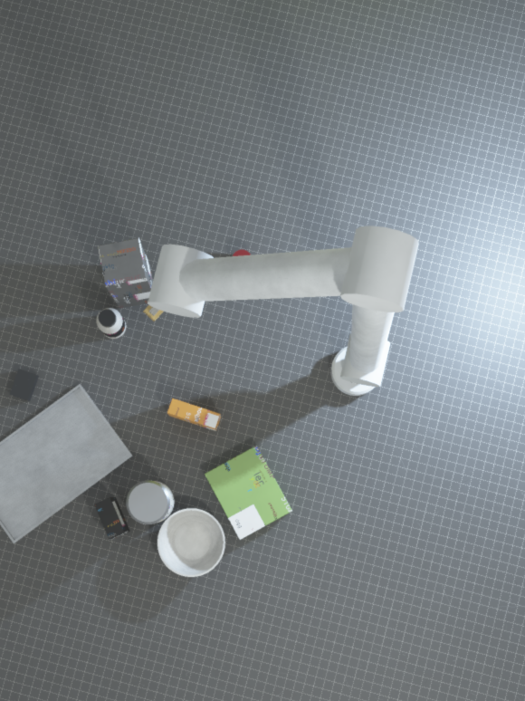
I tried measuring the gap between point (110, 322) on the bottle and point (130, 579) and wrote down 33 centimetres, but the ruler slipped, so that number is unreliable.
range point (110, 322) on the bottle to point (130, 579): 45 centimetres
